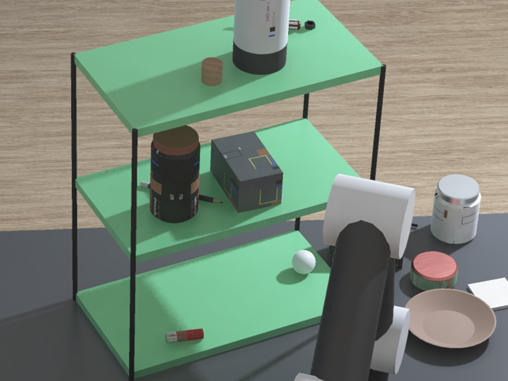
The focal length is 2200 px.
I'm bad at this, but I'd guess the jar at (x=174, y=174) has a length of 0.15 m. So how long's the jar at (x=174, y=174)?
It comes to about 0.16 m.
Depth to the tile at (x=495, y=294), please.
Looks like 3.95 m.
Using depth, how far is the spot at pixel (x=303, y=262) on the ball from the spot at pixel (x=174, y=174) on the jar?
That's roughly 0.44 m.
